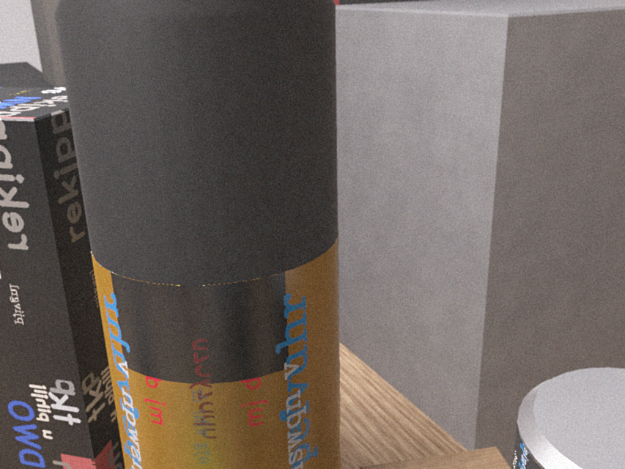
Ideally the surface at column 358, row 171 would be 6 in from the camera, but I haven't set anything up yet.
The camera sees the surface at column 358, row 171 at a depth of 48 in.
